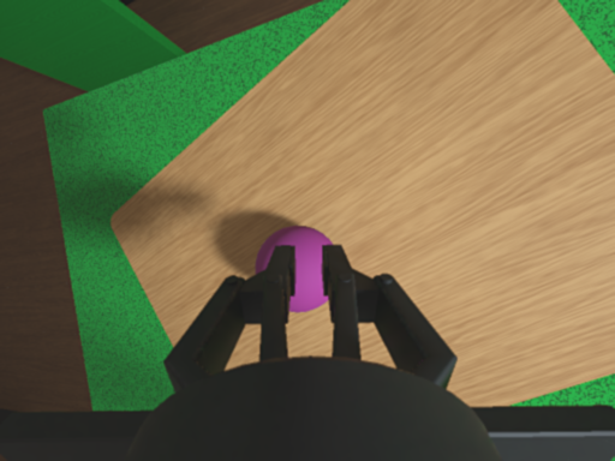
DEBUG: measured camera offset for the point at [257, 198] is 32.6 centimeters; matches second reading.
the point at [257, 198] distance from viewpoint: 32.6 centimeters.
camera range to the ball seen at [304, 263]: 22.7 centimeters.
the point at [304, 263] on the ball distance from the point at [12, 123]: 322.7 centimeters.
